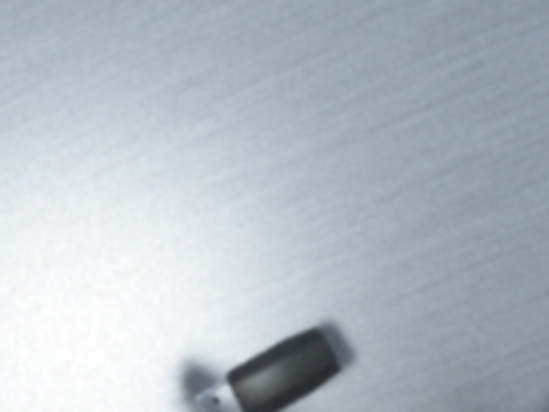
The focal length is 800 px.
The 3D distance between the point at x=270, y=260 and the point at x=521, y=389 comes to 4.8 cm.
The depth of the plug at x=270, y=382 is 13.9 cm.
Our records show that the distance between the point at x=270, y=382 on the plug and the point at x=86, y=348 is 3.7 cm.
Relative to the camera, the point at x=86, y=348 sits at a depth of 15.1 cm.
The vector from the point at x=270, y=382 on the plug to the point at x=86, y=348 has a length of 3.7 cm.
